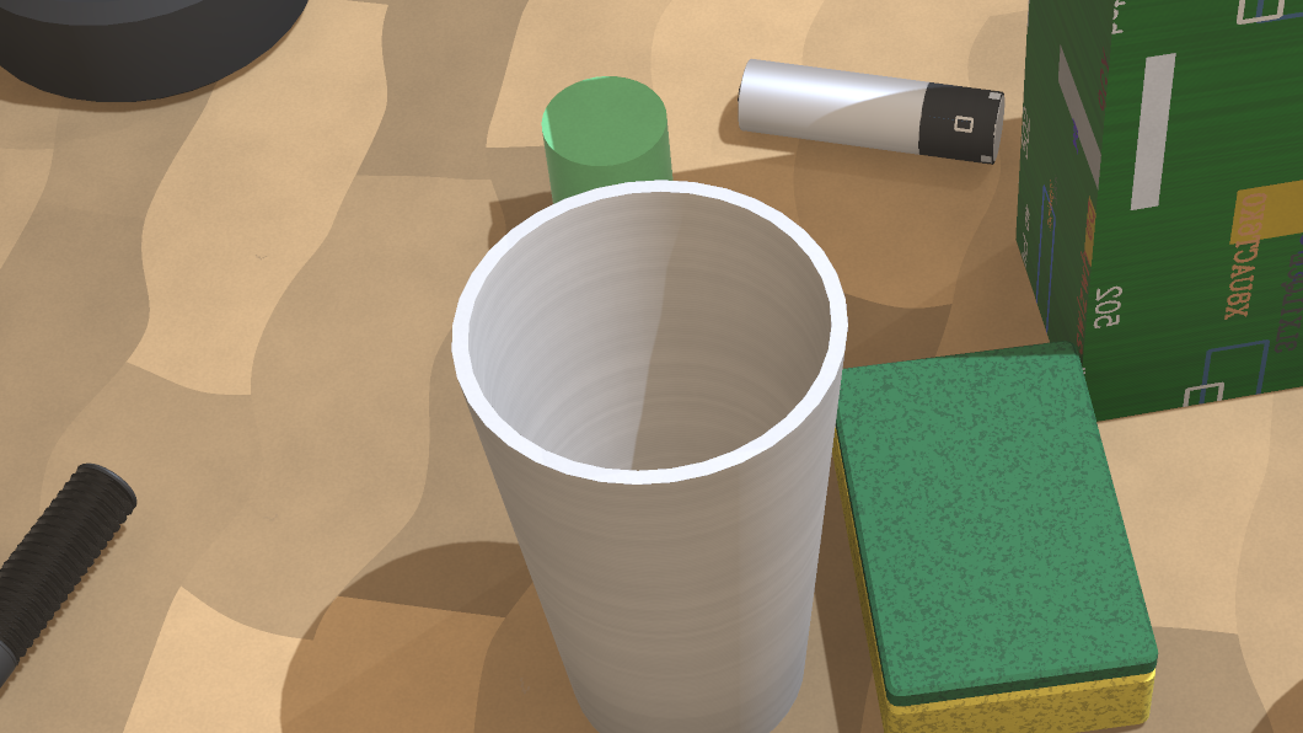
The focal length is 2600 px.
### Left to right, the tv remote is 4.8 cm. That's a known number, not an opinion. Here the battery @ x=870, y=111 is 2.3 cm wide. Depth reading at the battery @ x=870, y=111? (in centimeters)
84.1

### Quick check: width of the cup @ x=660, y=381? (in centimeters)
8.7

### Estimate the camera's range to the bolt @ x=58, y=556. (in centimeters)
73.7

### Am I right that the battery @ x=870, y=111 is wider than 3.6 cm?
no

